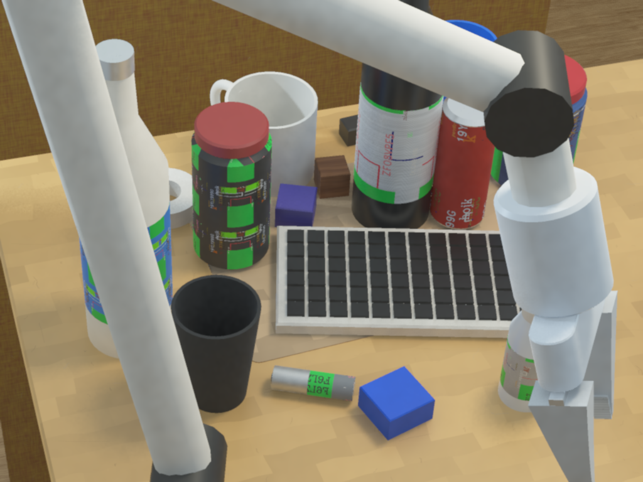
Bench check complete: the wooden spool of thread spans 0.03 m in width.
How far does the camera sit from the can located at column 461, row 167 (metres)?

Approx. 1.4 m

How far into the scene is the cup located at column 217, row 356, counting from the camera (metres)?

Approx. 1.21 m

